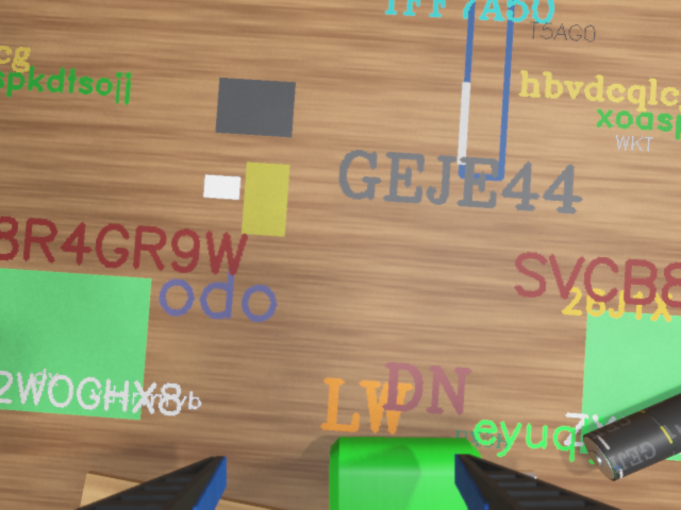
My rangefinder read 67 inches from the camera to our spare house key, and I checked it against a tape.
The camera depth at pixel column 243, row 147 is 6 inches.
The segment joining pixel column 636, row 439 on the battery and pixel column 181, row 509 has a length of 5 inches.
